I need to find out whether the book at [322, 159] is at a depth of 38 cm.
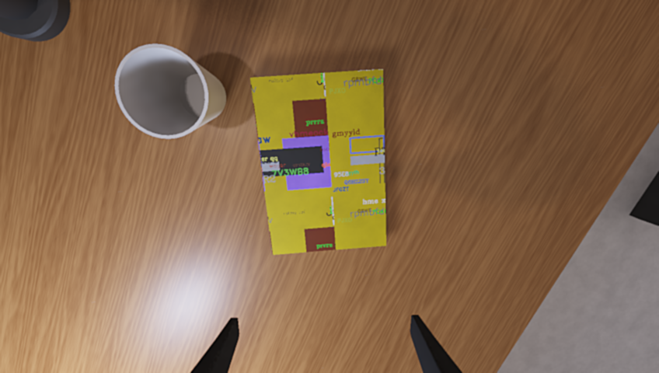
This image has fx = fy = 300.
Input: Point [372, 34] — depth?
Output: 36.3 cm
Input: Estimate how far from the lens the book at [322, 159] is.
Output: 38.3 cm
